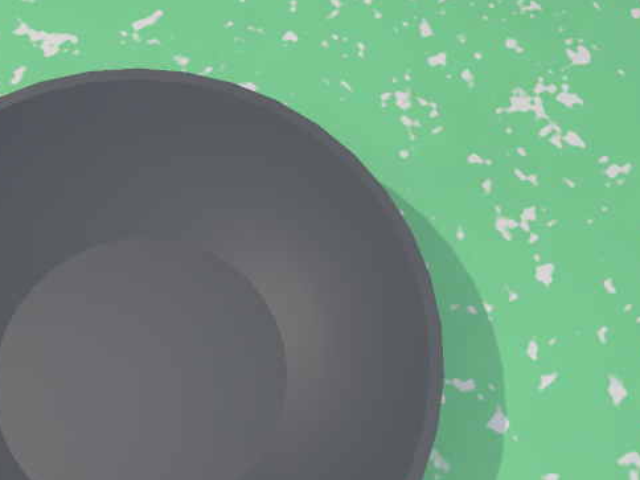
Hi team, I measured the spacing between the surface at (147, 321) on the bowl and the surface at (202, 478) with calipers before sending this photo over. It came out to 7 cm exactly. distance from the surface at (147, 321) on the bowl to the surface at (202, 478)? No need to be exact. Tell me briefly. I get 7 cm.
